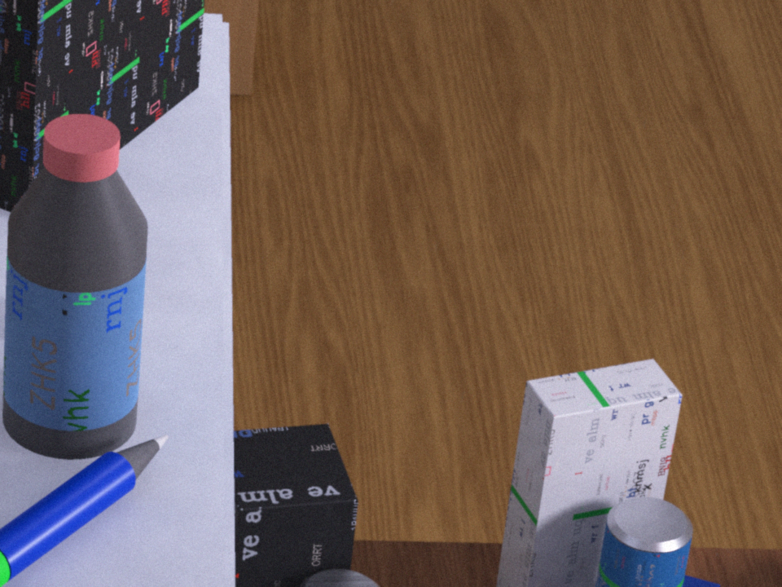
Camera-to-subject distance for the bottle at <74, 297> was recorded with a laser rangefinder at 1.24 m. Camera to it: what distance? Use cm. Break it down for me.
Depth ≈ 124.0 cm (given)
There's nothing to calculate: the depth is 124.0 cm.
